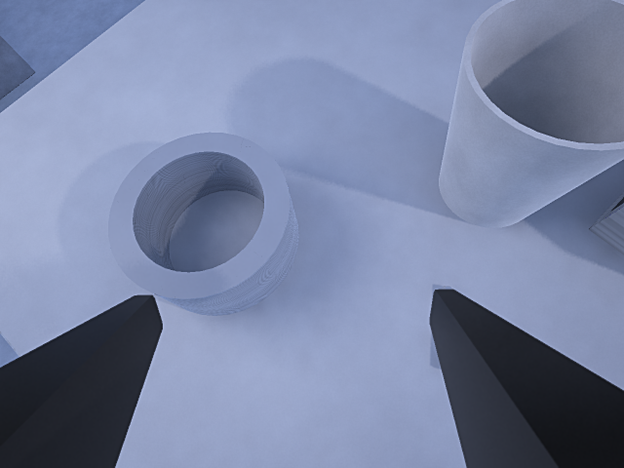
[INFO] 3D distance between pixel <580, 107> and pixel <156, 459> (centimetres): 30.5
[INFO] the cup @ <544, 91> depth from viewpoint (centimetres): 21.6
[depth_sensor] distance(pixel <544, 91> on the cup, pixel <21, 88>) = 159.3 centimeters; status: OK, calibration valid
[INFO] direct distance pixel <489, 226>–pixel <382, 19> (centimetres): 19.8
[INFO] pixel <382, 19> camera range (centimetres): 31.2
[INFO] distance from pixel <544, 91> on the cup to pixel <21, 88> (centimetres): 159.3
